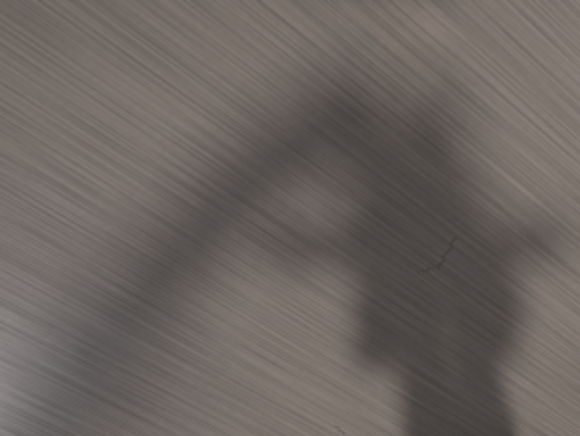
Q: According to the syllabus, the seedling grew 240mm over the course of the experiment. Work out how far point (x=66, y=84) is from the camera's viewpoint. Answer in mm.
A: The range from the camera to point (x=66, y=84) is 91mm.
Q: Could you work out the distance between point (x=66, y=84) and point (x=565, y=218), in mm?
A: Taking depth into account, point (x=66, y=84) and point (x=565, y=218) are 71mm apart.
